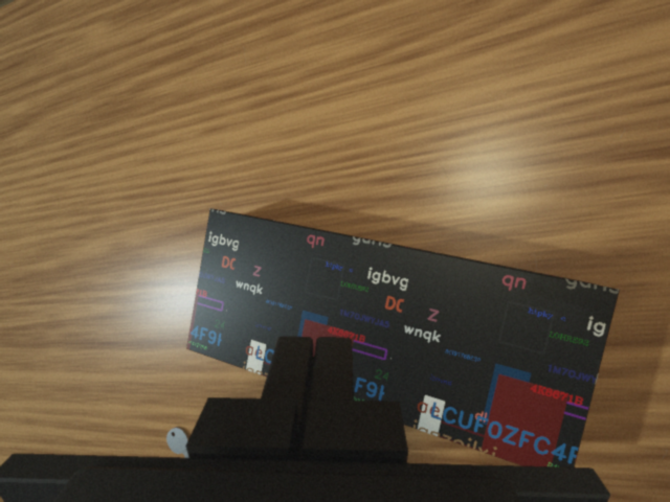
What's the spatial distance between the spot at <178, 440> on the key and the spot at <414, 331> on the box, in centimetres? Roughly 23.5 centimeters
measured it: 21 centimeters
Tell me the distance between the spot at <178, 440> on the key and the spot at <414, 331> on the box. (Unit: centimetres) 21 centimeters
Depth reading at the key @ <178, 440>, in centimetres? Roughly 25.6 centimeters
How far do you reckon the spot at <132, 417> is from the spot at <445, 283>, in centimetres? Roughly 27.3 centimeters
